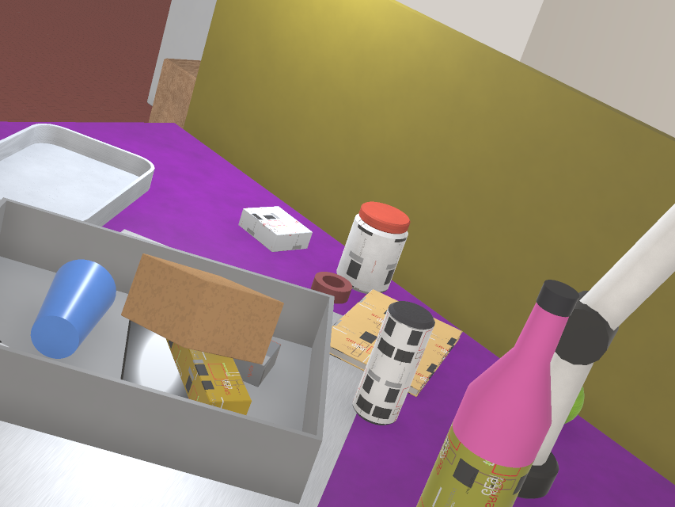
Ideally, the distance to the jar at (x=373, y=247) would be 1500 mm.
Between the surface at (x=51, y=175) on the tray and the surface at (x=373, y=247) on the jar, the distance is 471 mm.
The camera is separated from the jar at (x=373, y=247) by 1378 mm.
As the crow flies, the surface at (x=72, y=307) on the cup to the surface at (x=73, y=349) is 42 mm.
